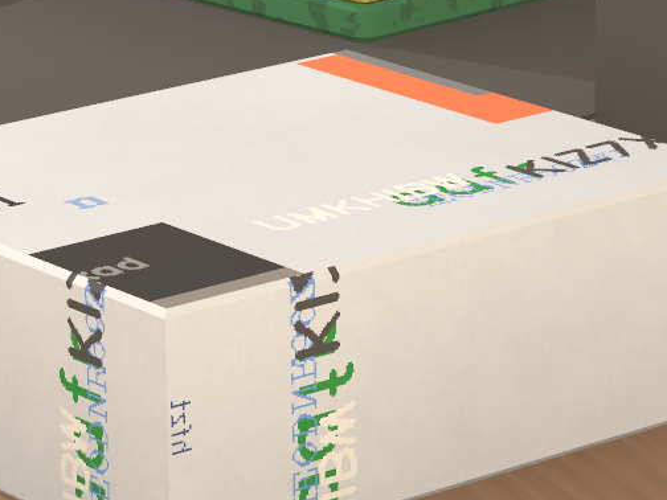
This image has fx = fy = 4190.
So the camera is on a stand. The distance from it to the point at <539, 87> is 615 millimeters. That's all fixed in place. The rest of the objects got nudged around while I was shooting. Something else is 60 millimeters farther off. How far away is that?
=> Going by the figure you gave, it's 675 millimeters.
